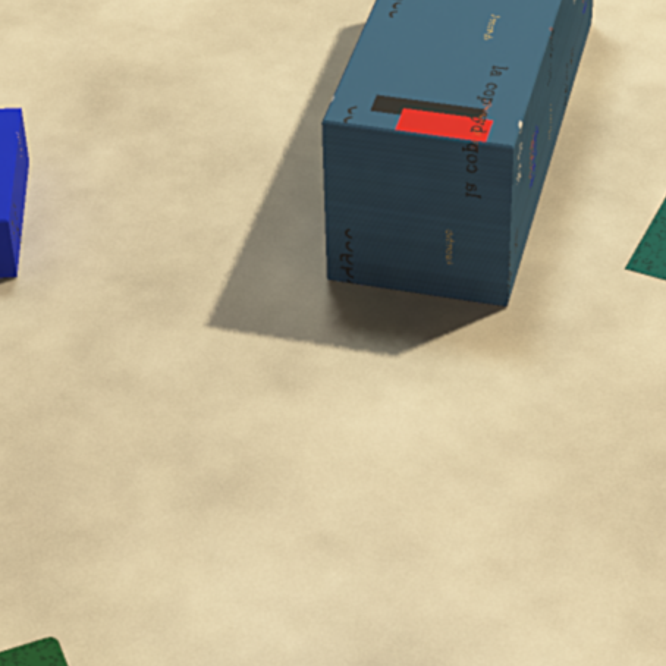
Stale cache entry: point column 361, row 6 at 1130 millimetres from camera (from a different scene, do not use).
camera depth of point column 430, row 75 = 789 millimetres
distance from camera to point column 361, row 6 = 963 millimetres
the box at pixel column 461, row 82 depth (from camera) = 785 millimetres
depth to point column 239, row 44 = 942 millimetres
